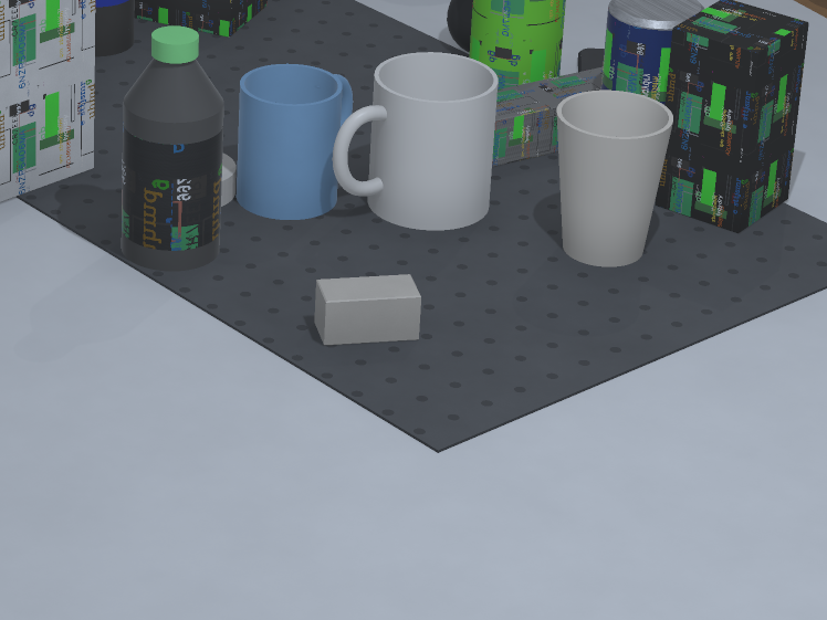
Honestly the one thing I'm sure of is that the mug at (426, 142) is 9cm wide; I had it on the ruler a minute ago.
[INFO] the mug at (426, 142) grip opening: 9cm.
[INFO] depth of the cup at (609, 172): 172cm.
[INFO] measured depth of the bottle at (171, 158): 171cm.
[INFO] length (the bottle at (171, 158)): 14cm.
